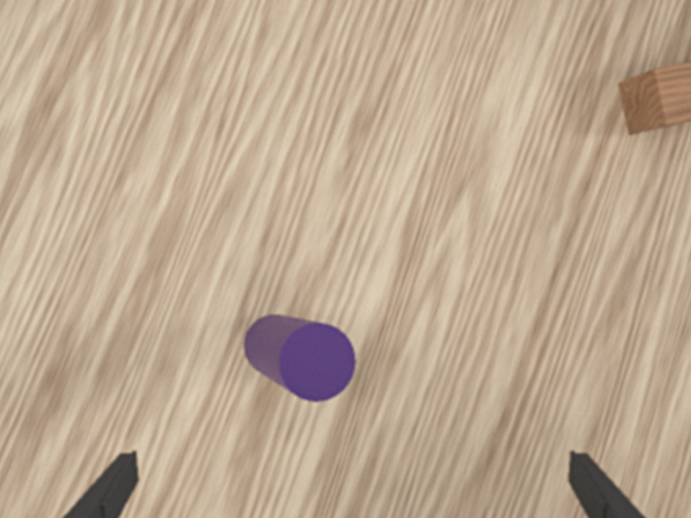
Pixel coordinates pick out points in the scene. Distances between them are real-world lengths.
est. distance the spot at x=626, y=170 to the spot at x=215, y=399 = 26 centimetres
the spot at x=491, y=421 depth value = 39 centimetres
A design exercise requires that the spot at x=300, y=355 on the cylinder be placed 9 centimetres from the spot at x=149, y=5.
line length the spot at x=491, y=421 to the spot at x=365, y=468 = 7 centimetres
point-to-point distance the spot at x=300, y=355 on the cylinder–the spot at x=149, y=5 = 18 centimetres
